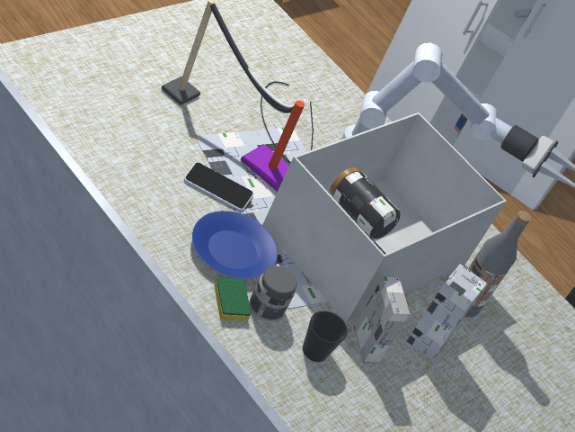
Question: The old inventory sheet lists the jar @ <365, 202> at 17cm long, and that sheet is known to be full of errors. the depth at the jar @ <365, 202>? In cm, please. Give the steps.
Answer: Actual size ~ 16.3 cm
Edges: (338, 175), (390, 230)
Size in pixels = sqrt((390 - 338)**2 + (230 - 175)**2) = 76 px
Focal length ~ 1180 px
Distance from the camera = focal length * actual size / size in pixels = 1180 * 16.3 / 76 = 253.1 cm
